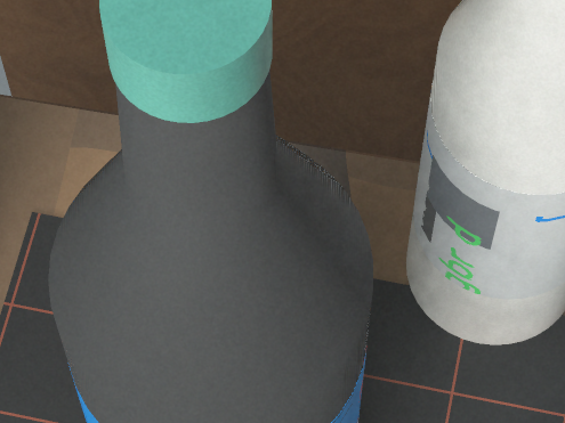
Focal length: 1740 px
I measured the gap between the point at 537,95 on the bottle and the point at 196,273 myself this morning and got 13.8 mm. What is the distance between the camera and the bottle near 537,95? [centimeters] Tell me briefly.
45.9 centimetres.

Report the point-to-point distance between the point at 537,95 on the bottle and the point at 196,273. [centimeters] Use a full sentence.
I think there's been a mix-up: it looks like 13.8 centimetres, not 13.8 mm.

